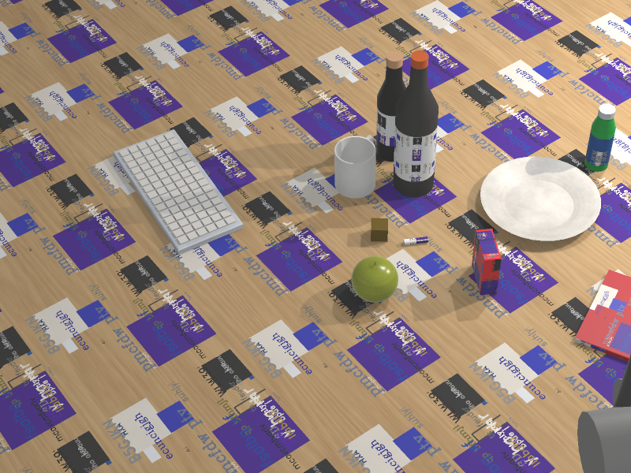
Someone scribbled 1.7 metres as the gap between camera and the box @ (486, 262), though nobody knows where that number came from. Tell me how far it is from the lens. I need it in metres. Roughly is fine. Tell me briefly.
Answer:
The depth is 2 metres.
